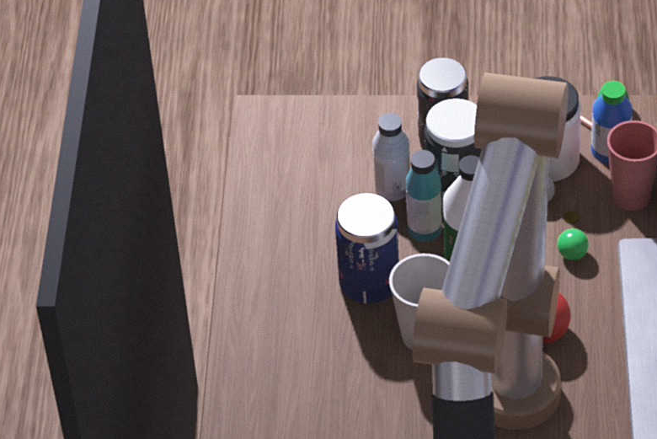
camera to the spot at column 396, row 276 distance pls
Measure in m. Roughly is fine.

About 3.2 m

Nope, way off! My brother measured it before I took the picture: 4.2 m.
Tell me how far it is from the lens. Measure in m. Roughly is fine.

4.2 m

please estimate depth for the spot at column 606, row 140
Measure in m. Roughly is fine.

About 4.5 m

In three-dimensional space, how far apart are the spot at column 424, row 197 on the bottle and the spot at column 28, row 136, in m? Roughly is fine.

About 1.7 m

